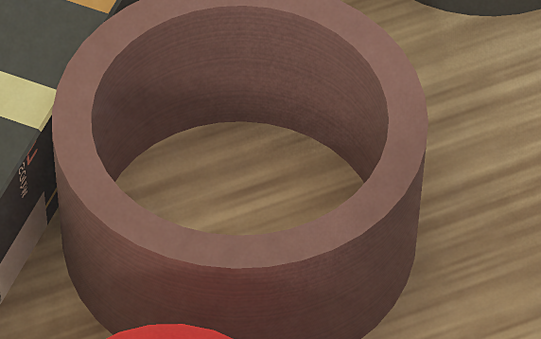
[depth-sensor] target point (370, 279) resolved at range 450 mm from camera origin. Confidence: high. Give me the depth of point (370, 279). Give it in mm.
450 mm.
